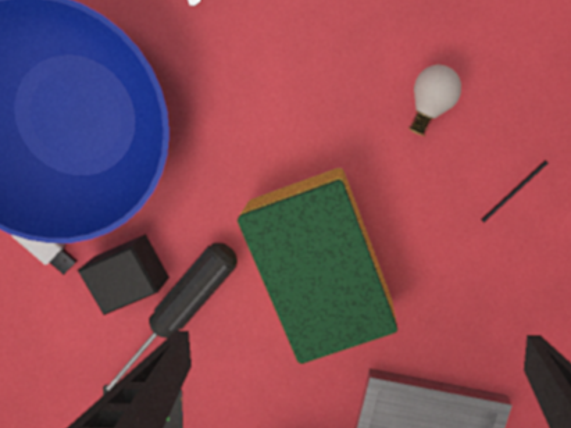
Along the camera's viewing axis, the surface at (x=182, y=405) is 410 mm out.
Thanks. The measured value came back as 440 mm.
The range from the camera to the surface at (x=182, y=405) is 440 mm.
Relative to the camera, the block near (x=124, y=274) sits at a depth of 384 mm.
